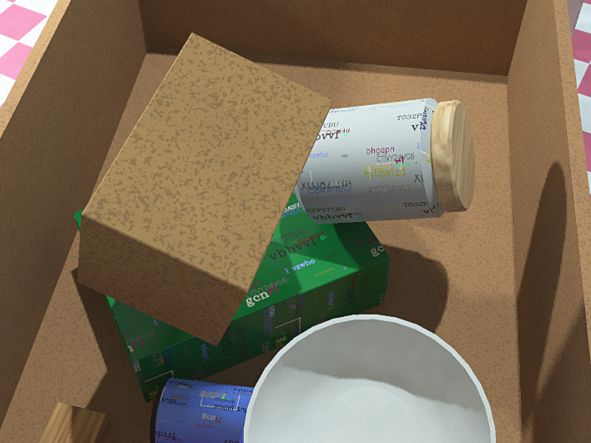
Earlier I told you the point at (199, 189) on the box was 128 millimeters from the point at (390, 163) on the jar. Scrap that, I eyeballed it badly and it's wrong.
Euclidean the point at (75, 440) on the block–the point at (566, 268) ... 344 millimeters
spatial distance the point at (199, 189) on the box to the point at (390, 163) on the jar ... 157 millimeters
